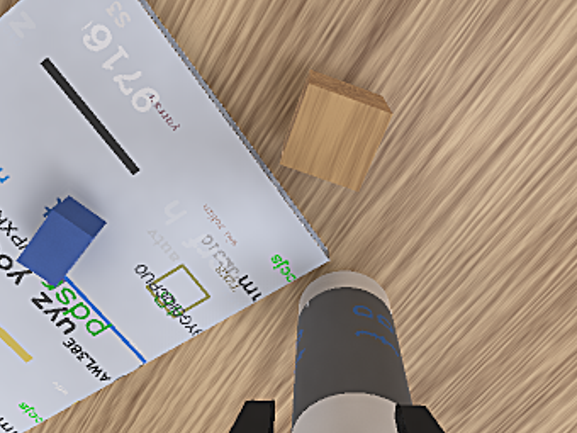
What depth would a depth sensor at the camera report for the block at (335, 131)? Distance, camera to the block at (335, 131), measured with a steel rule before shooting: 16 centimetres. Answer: 16 centimetres.
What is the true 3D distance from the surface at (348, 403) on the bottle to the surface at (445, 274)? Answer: Around 8.4 centimetres.
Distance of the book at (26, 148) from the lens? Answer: Around 18.9 centimetres.
